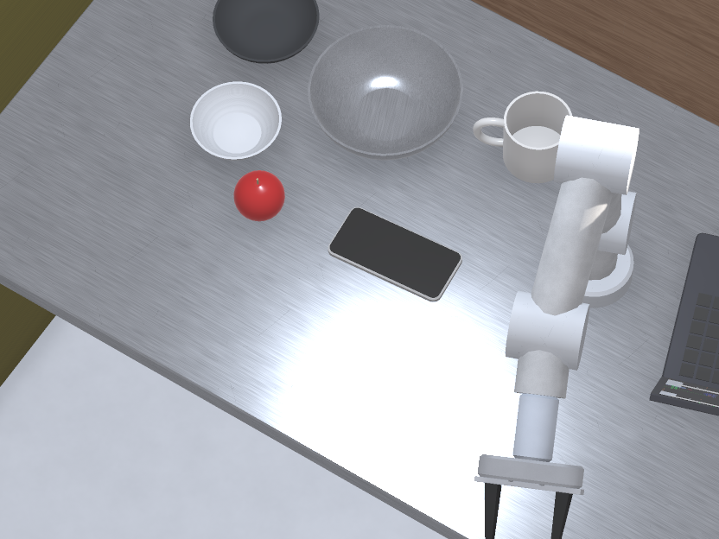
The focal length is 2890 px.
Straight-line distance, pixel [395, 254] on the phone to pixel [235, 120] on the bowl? Roughly 0.27 meters.
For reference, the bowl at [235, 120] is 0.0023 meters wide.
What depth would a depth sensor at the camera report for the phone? Roughly 3.4 meters.
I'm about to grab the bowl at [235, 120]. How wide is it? I think there's been a mix-up: it looks like 0.11 meters, not 0.0023 meters.
